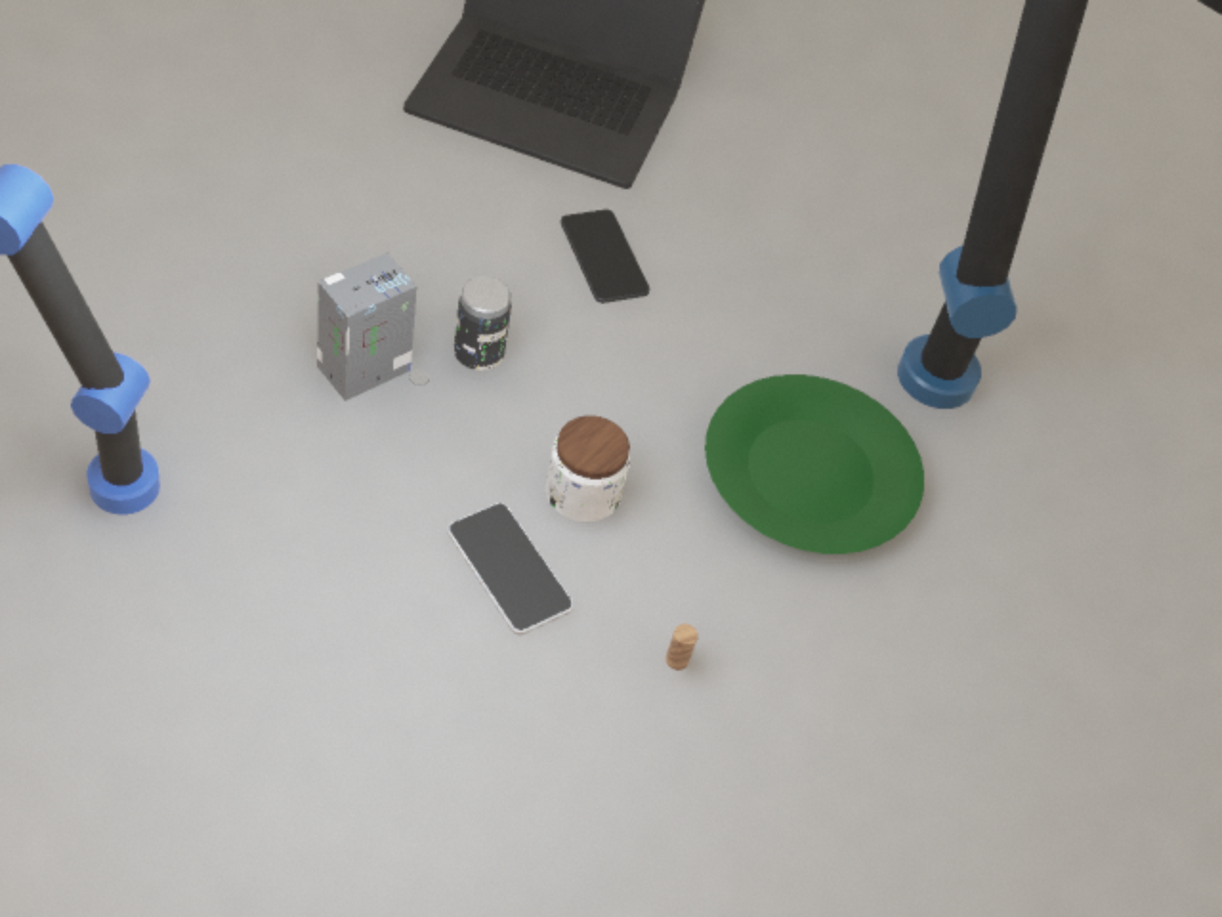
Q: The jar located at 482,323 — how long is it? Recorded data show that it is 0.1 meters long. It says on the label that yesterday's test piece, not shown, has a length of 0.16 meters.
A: 0.1 meters
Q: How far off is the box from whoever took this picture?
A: 1.6 meters
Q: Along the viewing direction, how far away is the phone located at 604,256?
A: 1.8 meters
